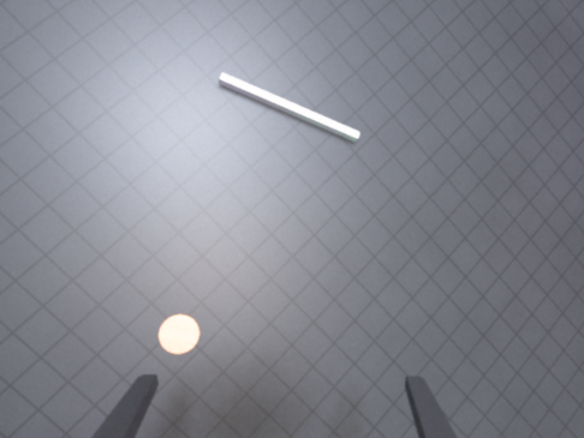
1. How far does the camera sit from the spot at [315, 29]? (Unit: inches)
9 inches.
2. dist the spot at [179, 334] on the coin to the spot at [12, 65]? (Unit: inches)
6.1 inches.
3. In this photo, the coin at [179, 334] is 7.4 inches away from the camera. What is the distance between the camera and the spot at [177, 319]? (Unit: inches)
7.4 inches.
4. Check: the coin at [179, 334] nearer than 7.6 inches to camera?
Yes.
